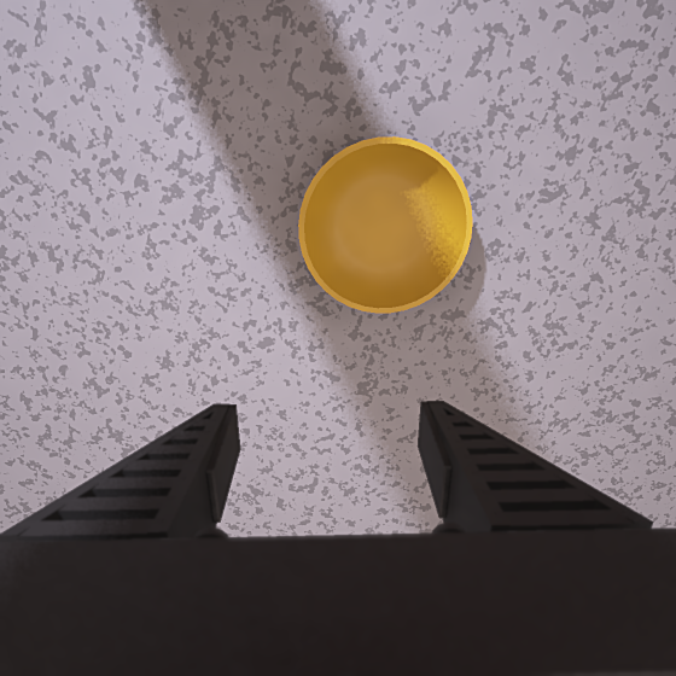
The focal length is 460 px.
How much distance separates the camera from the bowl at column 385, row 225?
26.3 cm.

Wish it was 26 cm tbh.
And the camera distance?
26.3 cm.

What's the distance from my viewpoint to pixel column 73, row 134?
24.8 cm.

